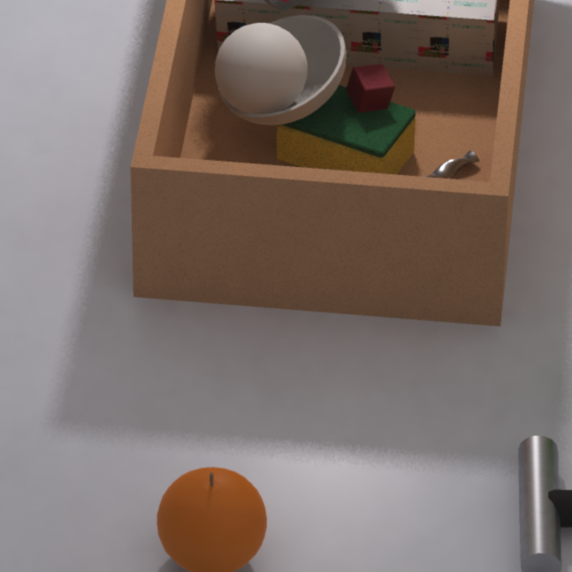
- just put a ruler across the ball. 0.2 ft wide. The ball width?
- 0.2 ft
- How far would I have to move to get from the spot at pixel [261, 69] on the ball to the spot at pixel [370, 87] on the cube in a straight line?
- It comes to 0.3 ft.
